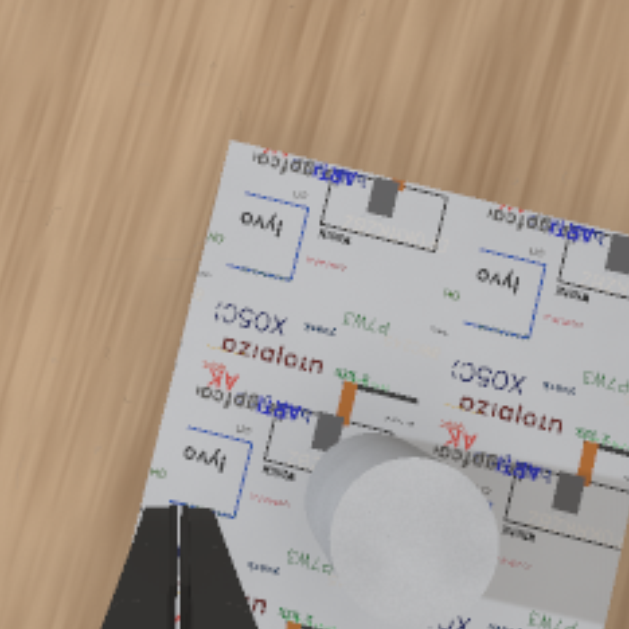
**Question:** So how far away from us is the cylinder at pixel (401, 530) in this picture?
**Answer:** About 26.9 cm.

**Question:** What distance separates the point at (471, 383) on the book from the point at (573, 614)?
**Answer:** Approximately 8 cm.

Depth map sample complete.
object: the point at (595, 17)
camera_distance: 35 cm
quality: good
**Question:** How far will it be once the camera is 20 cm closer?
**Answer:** Going by the figure you gave, it's 15 cm.

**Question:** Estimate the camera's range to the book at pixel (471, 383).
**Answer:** Depth: 33 cm.

